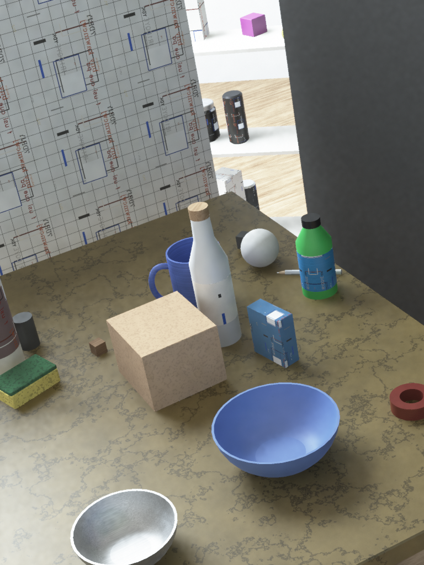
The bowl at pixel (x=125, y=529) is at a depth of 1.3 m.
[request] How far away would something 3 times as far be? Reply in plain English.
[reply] That would be 3.9 m.
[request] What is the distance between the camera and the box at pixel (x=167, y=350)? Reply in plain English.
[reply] The box at pixel (x=167, y=350) has a depth from the camera of 1.5 m.
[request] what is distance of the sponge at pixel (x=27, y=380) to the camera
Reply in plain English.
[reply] Seen from the camera, the sponge at pixel (x=27, y=380) lies at a depth of 1.6 m.
